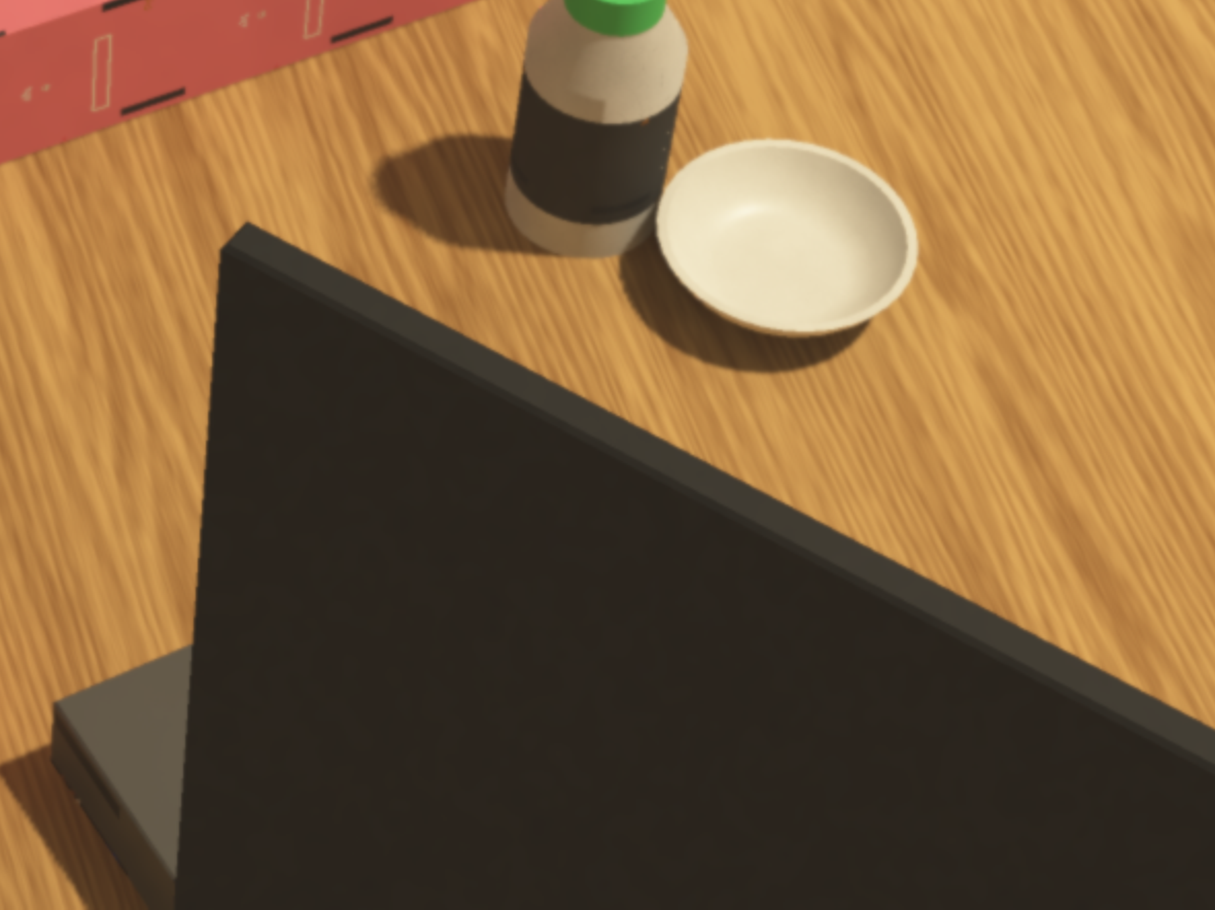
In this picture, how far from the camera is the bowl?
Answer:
approximately 1.34 m
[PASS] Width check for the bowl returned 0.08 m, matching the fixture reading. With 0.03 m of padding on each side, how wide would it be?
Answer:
0.14 m
